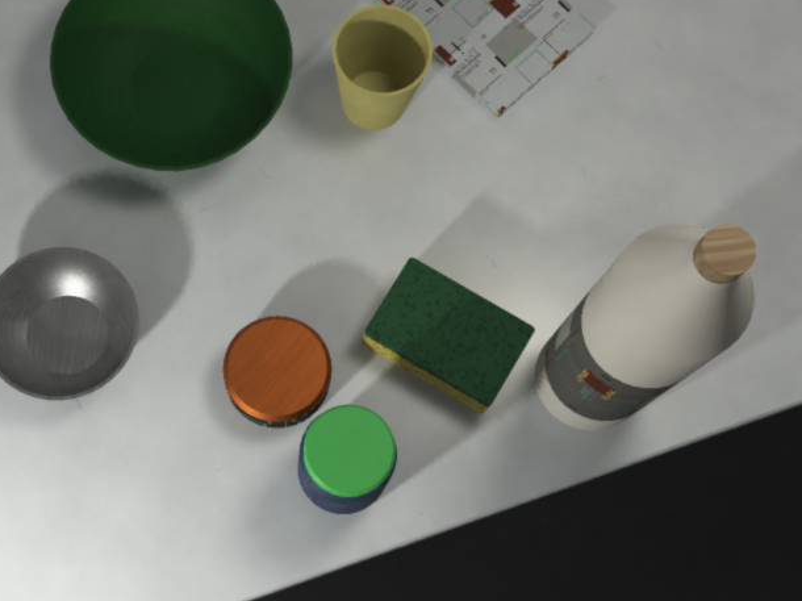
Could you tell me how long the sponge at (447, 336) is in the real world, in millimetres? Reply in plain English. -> My estimate is 111 millimetres.
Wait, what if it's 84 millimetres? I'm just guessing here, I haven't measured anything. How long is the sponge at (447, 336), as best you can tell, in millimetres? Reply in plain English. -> Around 111 millimetres long.
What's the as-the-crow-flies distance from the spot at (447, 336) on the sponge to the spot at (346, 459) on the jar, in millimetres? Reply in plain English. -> About 152 millimetres apart.
